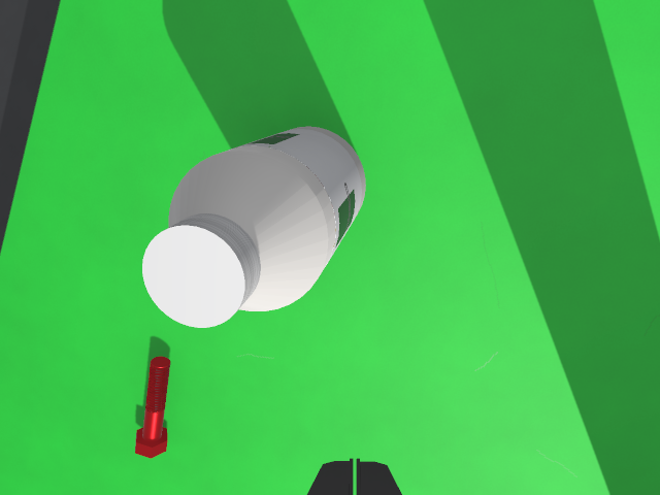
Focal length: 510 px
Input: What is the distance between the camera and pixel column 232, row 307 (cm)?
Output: 14 centimetres
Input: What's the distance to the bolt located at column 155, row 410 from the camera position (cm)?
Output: 31.6 centimetres
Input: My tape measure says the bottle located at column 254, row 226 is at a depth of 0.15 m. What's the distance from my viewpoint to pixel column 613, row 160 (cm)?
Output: 23.1 centimetres
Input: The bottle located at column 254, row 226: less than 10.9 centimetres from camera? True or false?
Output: false
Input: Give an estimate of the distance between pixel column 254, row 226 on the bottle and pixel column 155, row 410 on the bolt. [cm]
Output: 21.1 centimetres
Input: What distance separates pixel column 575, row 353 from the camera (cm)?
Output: 26.2 centimetres
